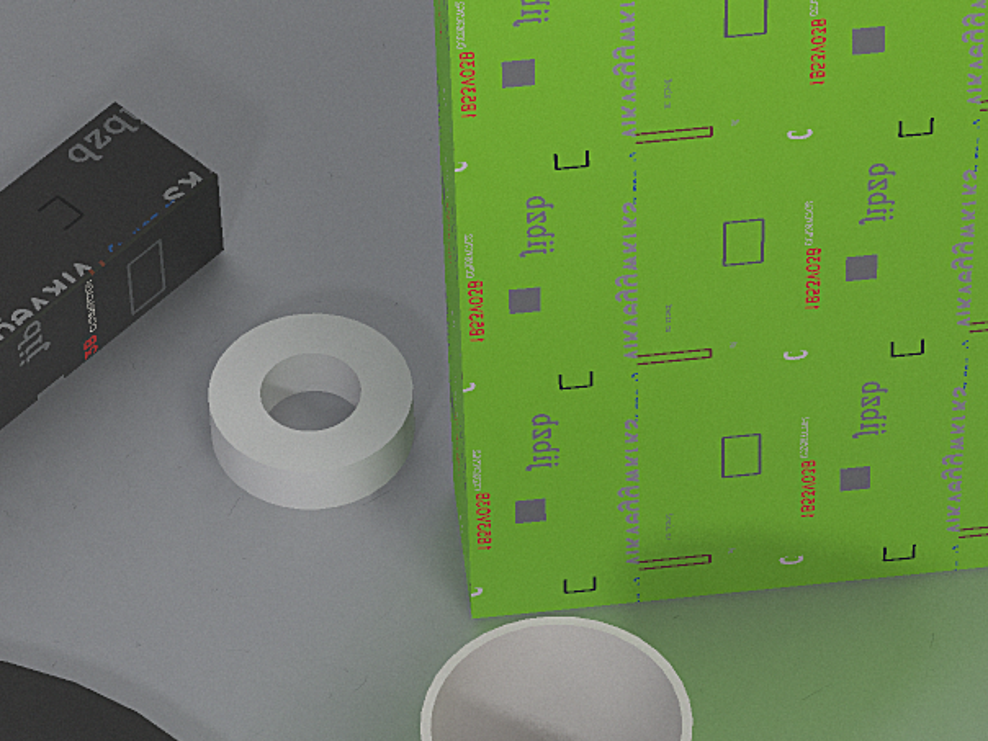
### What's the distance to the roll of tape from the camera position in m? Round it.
2.2

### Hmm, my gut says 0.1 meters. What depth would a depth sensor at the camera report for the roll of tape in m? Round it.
2.2

